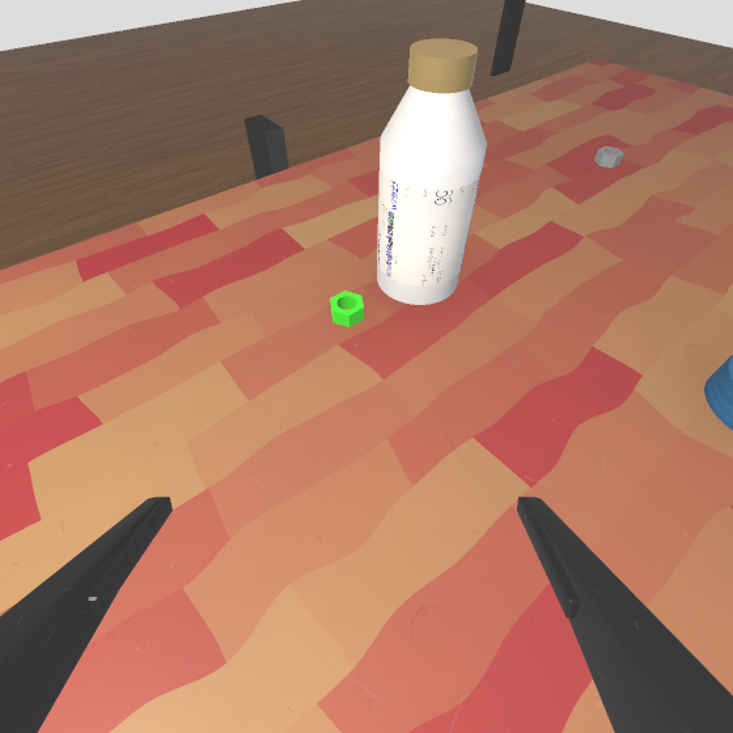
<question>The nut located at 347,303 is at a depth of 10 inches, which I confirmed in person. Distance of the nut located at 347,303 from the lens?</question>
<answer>10 inches.</answer>
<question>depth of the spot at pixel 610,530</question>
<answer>6.8 inches.</answer>
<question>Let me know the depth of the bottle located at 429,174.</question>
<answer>7.8 inches.</answer>
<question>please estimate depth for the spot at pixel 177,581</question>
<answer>6.4 inches.</answer>
